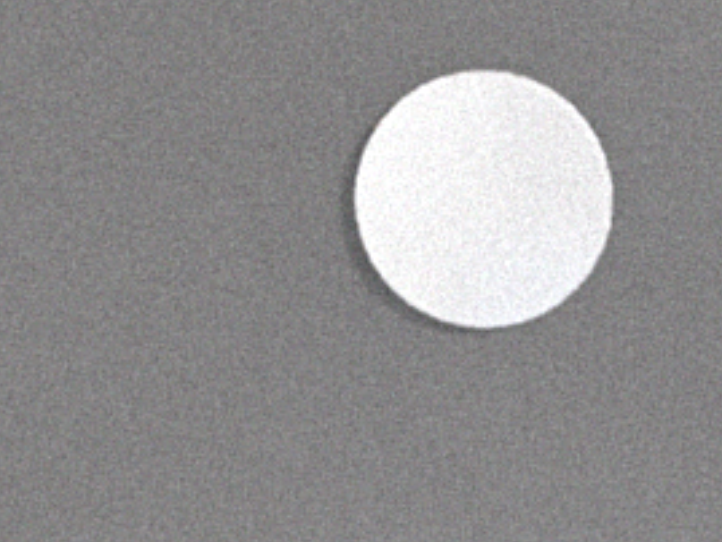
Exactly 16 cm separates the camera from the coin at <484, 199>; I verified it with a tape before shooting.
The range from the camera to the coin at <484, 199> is 16 cm.
